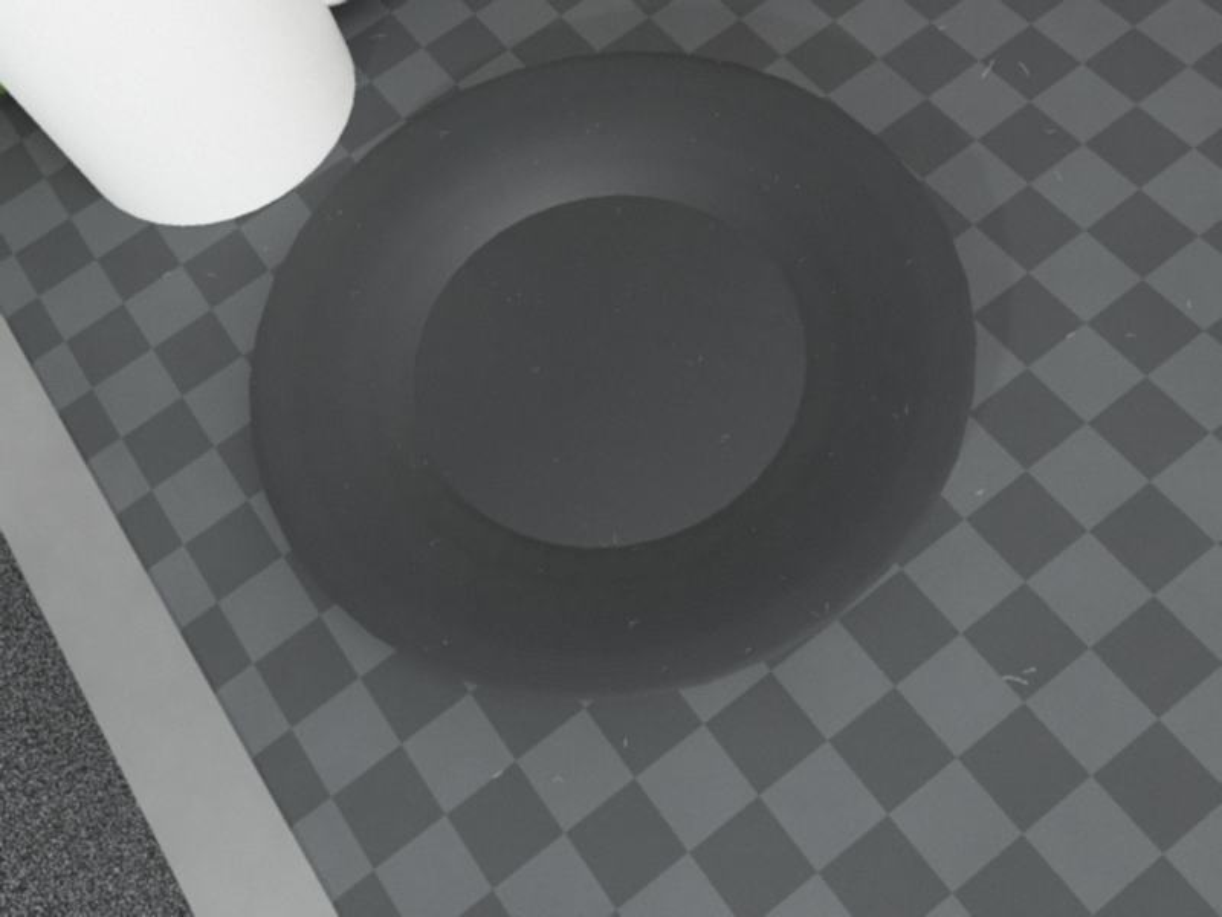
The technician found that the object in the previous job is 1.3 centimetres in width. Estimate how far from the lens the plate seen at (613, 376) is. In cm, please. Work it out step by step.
True size ≈ 18.1 cm
Edge pixels: (272, 509), (952, 242)
Size in the image = √((952 - 272)² + (509 - 242)²) = 731 px
Focal length ≈ 1080 px
Depth = focal length × true size / size in the image = 1080 × 18.1 / 731 = 26.7 cm
